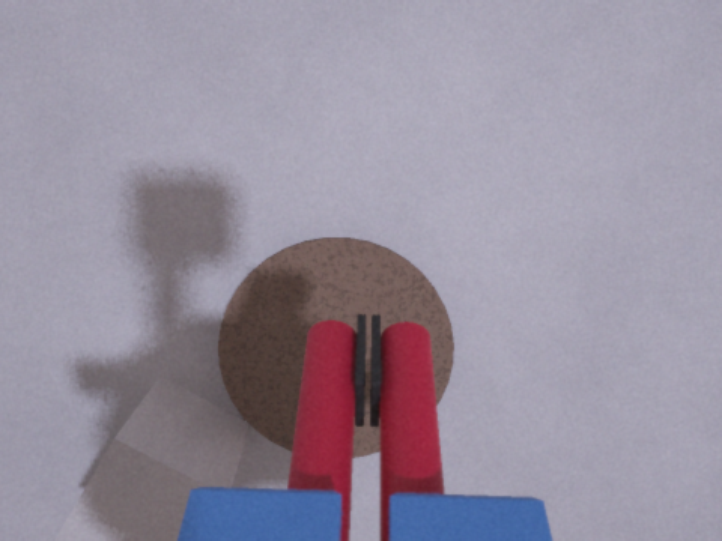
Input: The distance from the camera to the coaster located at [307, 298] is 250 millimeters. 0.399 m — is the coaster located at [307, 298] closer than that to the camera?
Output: Yes.
